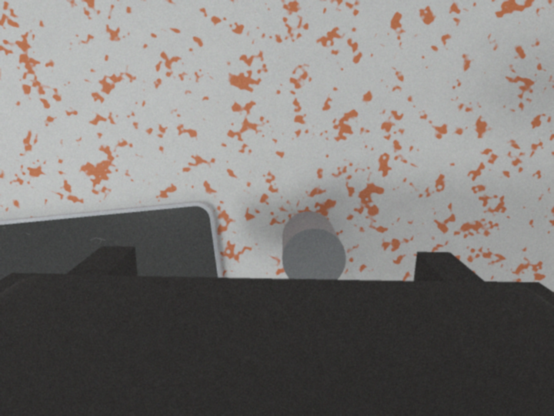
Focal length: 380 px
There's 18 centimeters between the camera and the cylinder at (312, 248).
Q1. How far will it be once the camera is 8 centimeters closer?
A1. It works out to 10 centimeters.

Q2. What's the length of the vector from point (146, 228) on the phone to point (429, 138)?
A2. It comes to 16.6 centimeters.

